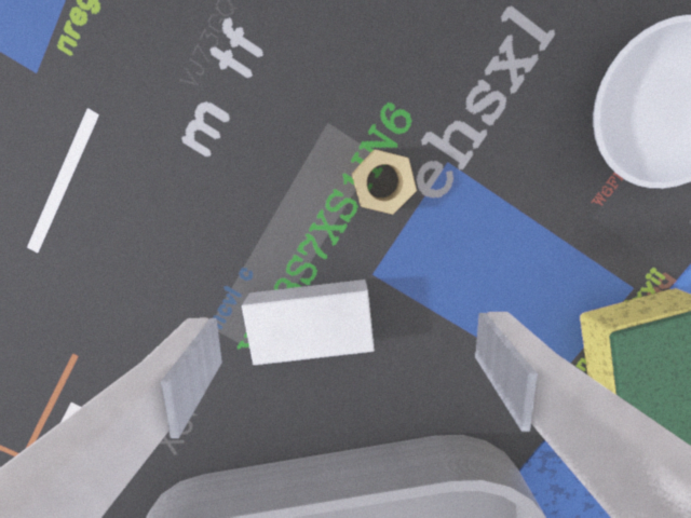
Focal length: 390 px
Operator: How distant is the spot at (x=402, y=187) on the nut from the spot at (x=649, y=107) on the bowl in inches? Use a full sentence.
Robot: Going straight from the spot at (x=649, y=107) on the bowl to the spot at (x=402, y=187) on the nut covers 5.9 in.
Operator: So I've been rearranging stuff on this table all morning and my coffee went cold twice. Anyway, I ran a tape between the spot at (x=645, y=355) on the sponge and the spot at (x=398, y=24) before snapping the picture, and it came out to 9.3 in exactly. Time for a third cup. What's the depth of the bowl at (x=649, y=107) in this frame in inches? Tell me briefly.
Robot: The bowl at (x=649, y=107) is at a depth of 8.7 in.
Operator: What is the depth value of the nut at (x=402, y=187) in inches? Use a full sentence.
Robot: Seen from the camera, the nut at (x=402, y=187) lies at a depth of 8.5 in.
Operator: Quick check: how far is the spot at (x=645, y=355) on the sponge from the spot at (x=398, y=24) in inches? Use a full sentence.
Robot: A string stretched from the spot at (x=645, y=355) on the sponge to the spot at (x=398, y=24) would measure 9.3 in.
